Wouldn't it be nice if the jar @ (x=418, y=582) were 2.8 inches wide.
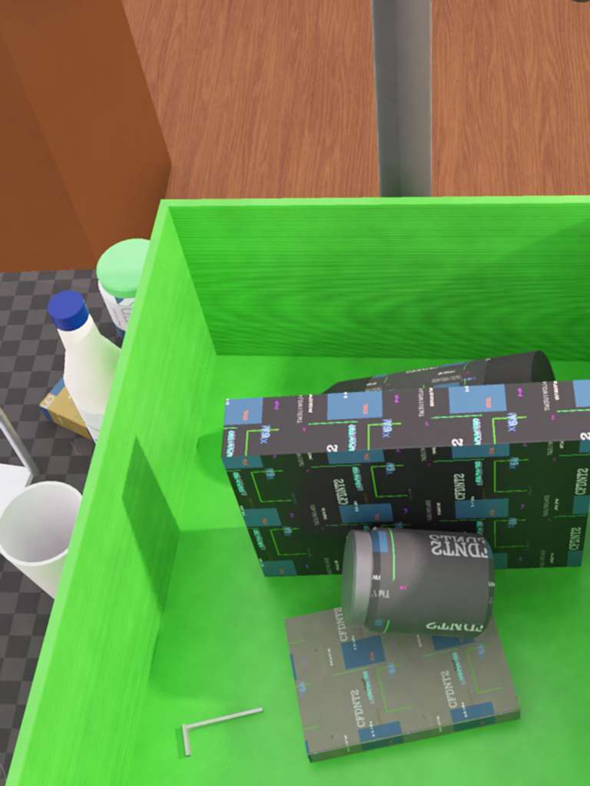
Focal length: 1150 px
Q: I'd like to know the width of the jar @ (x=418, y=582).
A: About 3.2 inches across.
